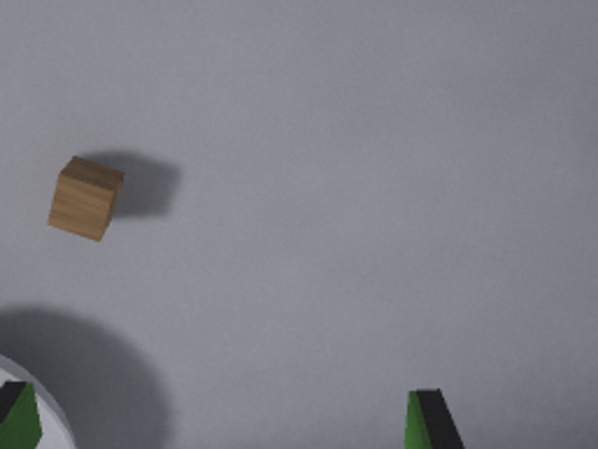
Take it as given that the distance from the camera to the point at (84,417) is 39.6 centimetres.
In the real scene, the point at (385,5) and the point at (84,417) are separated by 28.2 centimetres, point to point.
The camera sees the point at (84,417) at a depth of 39.6 centimetres.
